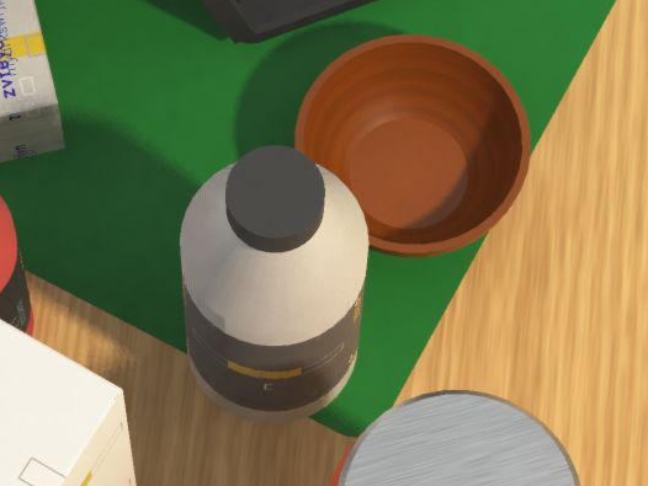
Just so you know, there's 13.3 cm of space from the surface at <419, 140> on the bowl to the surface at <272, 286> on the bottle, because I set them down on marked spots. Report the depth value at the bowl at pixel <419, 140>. 88 cm
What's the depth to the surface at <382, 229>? 86.8 cm
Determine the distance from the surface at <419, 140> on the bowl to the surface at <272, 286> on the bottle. 13.3 cm
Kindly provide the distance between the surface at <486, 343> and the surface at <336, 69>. 9.2 cm
